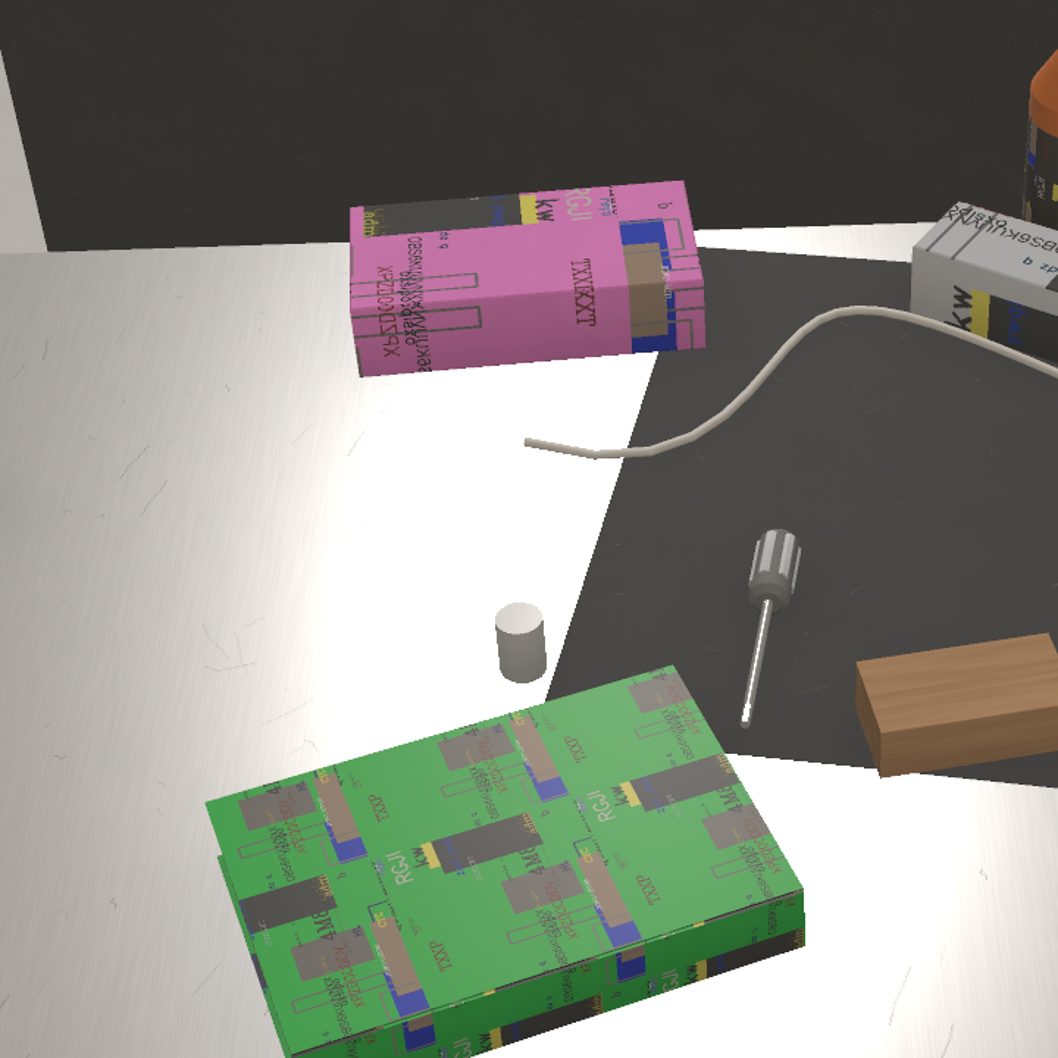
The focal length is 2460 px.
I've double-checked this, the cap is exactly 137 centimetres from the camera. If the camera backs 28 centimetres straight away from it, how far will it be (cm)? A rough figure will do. 165
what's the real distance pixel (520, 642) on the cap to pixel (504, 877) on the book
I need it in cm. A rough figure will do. 19
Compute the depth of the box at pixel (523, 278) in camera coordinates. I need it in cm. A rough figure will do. 161
